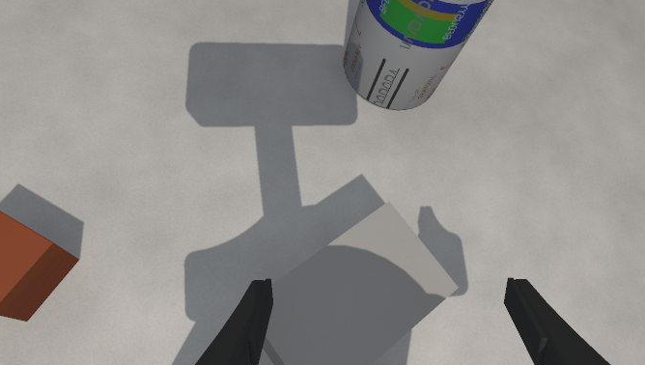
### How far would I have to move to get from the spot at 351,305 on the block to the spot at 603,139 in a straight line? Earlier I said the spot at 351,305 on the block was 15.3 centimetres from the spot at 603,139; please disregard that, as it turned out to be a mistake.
20.2 centimetres

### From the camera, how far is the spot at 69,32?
22.5 centimetres

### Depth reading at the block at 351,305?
13.7 centimetres

